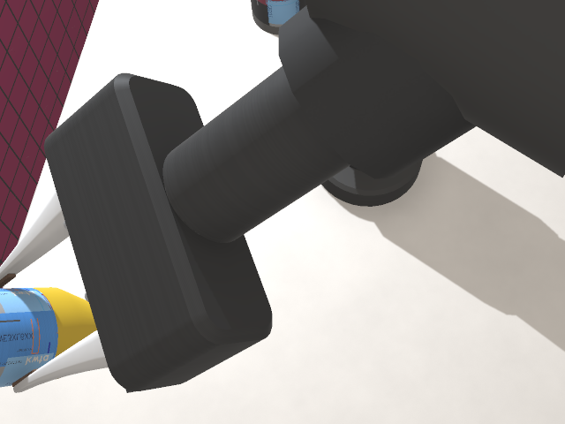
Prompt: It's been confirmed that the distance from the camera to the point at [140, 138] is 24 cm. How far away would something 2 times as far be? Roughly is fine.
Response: 48 cm

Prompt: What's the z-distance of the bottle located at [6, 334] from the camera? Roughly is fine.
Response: 28 cm

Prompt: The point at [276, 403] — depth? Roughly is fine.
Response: 56 cm

